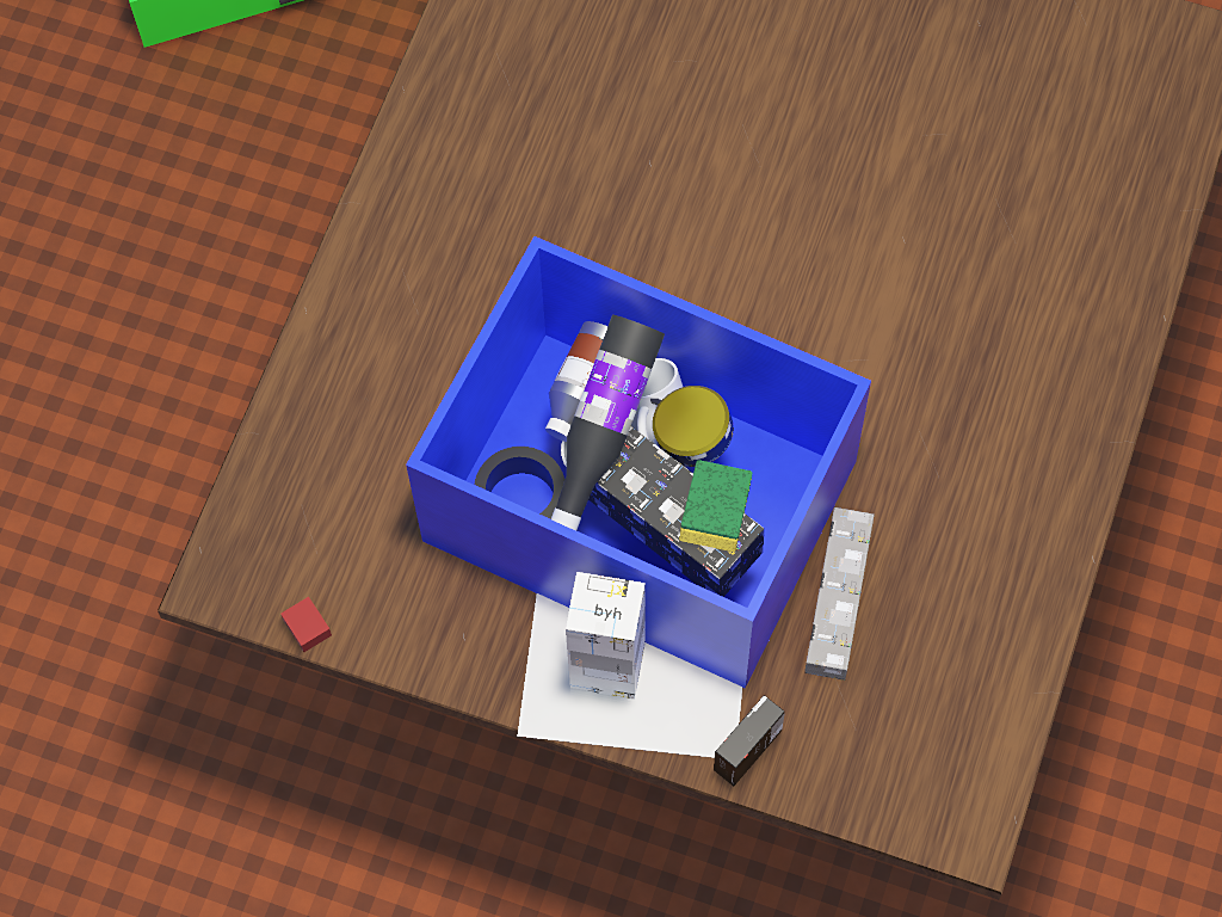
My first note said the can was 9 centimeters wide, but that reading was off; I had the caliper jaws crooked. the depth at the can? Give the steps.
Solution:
Actual span ≈ 8.4 cm
Opposite edges: (656, 440), (728, 411)
Span in the image = √((728 − 656)² + (440 − 411)²) = 78 px
Focal length ≈ 2610 px
Depth = focal length × actual span ÷ span in the image = 2610 × 8.4 ÷ 78 = 281.1 cm
